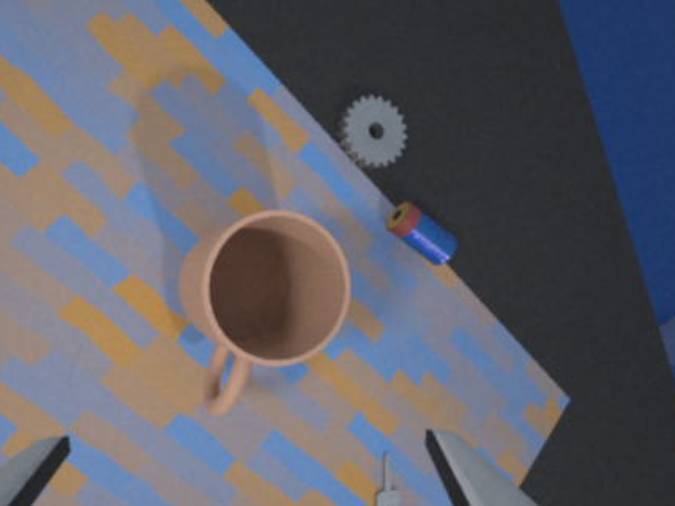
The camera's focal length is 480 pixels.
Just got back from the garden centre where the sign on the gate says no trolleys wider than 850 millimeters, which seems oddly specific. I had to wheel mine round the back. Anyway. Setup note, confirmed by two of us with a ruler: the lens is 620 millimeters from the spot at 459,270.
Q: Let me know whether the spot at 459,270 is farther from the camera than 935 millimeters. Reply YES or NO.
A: NO.
